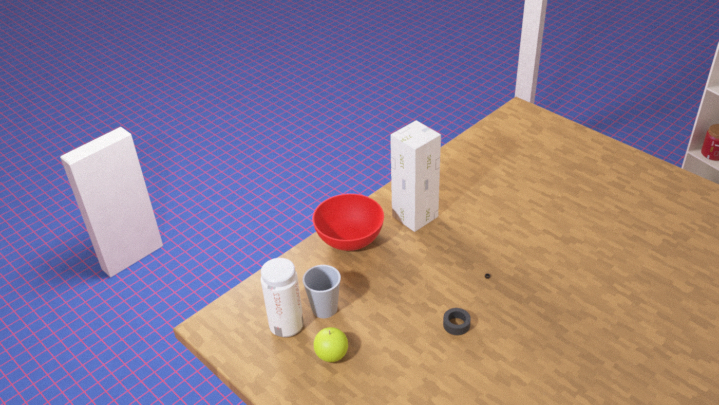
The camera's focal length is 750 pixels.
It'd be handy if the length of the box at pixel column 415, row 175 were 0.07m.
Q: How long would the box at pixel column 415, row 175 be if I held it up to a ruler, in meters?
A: 0.23
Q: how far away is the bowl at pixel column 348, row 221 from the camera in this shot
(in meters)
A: 1.58
